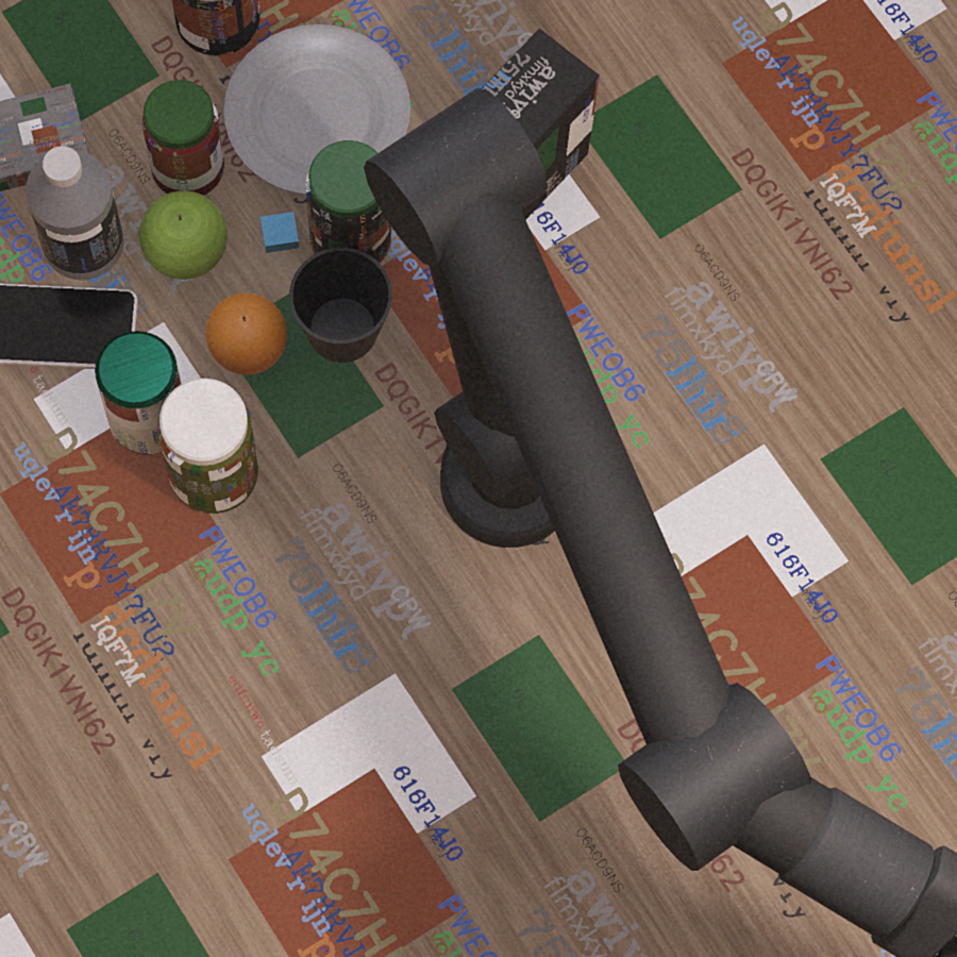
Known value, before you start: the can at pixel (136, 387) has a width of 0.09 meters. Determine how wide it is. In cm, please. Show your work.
Real size ≈ 9.0 cm (your figure)
No estimate is needed, so the answer is 9.0 cm.
